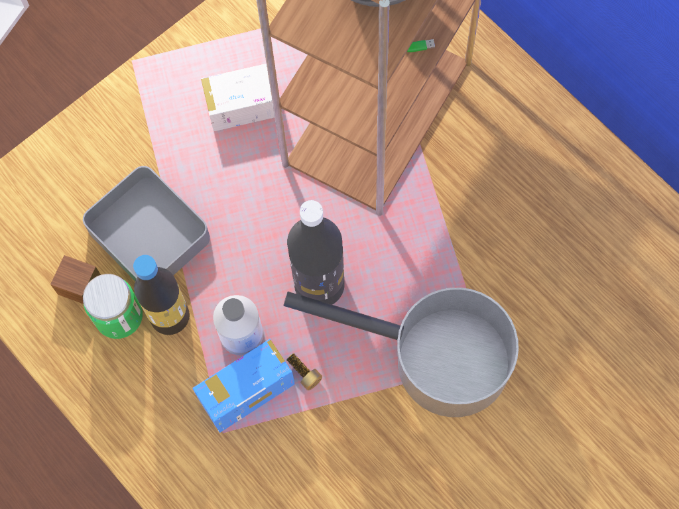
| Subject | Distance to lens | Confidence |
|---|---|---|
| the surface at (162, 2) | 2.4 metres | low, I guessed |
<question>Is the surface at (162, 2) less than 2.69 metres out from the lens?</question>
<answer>No</answer>
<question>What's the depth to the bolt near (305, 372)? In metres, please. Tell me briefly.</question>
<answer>Measured from the camera, the bolt near (305, 372) is 1.88 metres away.</answer>
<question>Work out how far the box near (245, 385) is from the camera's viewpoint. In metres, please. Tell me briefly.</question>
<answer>Measured from the camera, the box near (245, 385) is 1.82 metres away.</answer>
